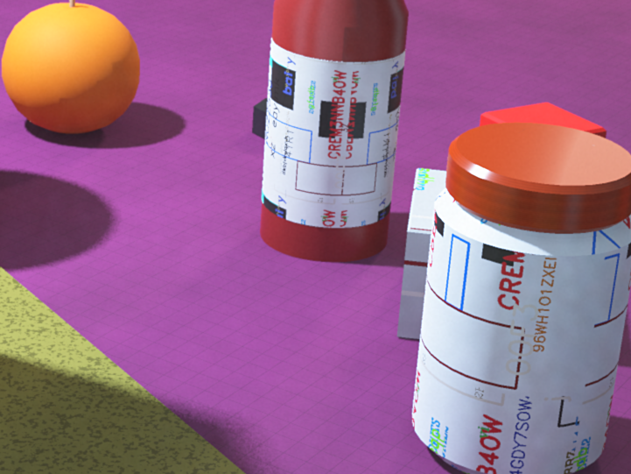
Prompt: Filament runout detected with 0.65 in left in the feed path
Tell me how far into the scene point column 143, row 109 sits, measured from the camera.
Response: Along the camera's viewing axis, point column 143, row 109 is 31.2 in out.

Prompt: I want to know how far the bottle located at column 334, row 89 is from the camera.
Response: The z-distance from the camera to the bottle located at column 334, row 89 is 24.1 in.

